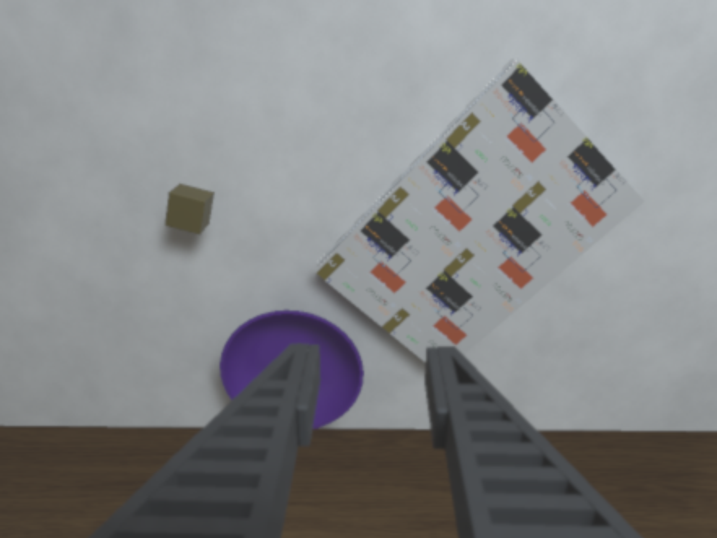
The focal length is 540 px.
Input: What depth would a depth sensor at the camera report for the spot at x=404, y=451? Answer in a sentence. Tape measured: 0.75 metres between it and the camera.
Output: The camera is 0.75 metres from the spot at x=404, y=451.
